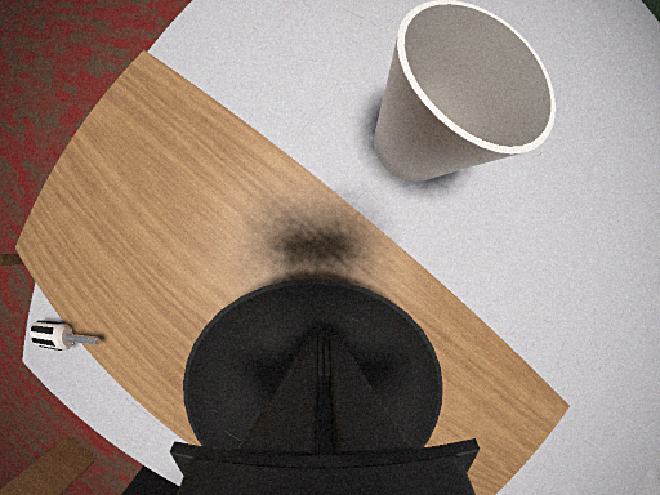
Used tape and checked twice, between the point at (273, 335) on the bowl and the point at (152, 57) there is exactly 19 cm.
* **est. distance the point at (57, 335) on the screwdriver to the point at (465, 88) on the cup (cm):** 26
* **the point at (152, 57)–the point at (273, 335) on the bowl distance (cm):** 19
